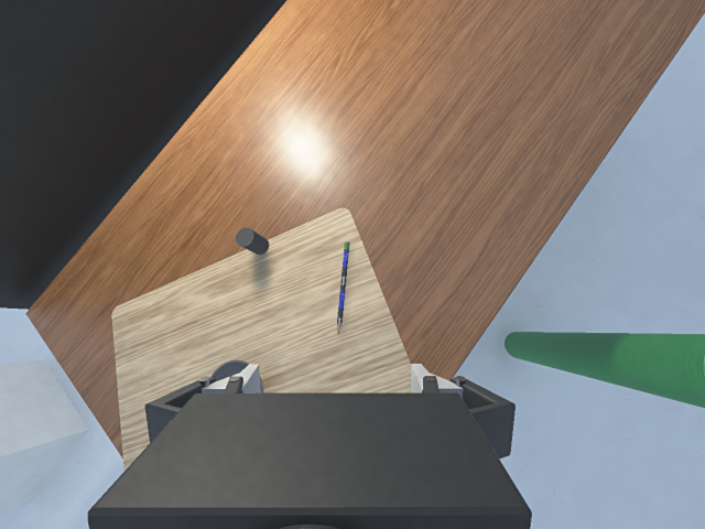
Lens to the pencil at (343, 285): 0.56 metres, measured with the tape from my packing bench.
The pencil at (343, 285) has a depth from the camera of 0.56 metres.
